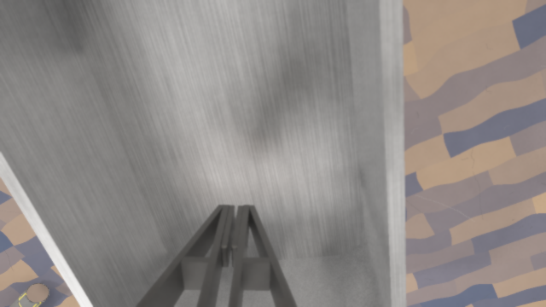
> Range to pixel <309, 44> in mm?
103mm.
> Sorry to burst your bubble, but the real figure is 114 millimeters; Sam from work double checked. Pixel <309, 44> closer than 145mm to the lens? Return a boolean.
True
